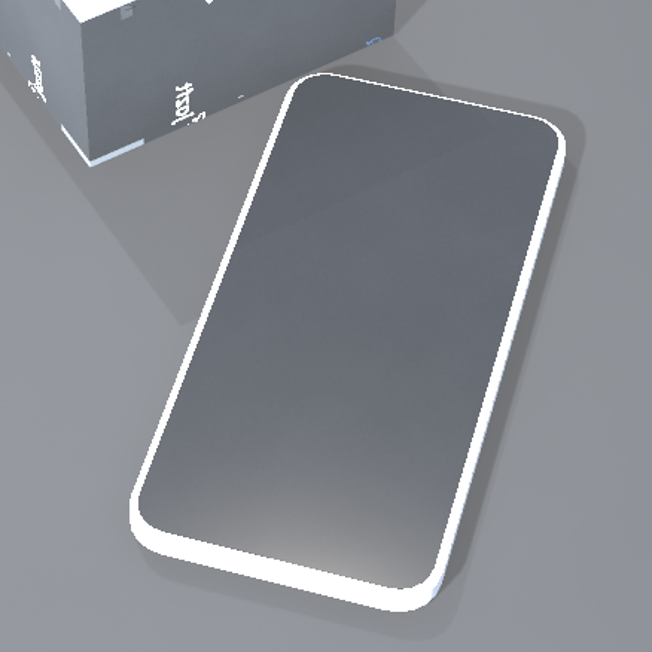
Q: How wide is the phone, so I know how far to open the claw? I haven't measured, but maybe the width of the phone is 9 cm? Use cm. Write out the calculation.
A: Depth ≈ 64.3 cm
Opposite edges: (208, 294), (500, 379)
Apparent span = √((500 − 208)² + (379 − 294)²) = 304 px
Focal length ≈ 2580 px
Real span = depth × apparent span ÷ focal length = 64.3 × 304 ÷ 2580 = 7.6 cm
